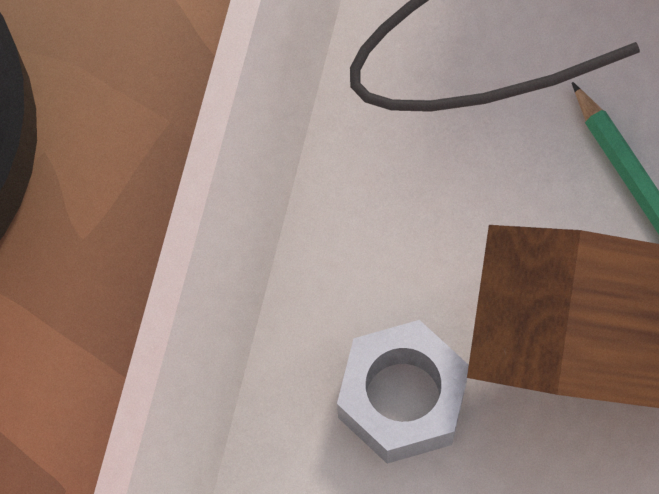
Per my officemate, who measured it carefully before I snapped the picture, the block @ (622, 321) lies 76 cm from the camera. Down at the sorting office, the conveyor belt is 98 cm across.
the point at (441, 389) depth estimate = 83 cm
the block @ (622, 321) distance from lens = 76 cm
